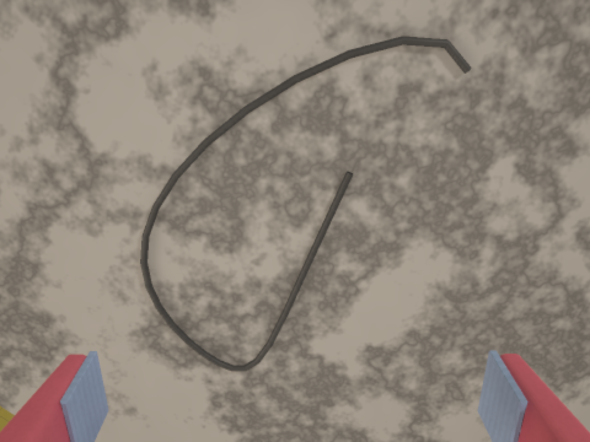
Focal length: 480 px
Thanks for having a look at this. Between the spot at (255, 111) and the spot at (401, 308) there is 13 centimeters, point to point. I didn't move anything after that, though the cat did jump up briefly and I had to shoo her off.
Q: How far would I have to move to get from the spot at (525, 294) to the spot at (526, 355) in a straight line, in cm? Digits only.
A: 4
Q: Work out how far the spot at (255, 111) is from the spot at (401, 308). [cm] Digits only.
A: 13
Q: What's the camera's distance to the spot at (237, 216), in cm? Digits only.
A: 24
